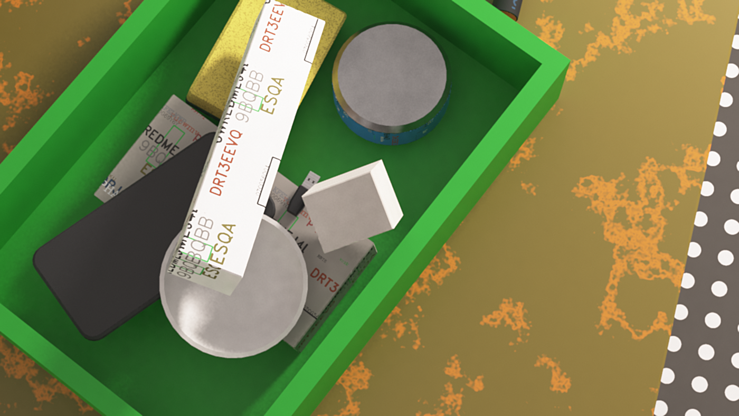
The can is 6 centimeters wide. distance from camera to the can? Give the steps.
Real span: about 6.0 cm (as stated)
Opposite edges: (332, 83), (451, 83)
Apparent span = 451 - 332 = 119 px
Focal length: about 1600 px
Depth = focal length * real span / apparent span = 1600 * 6.0 / 119 = 80.7 cm
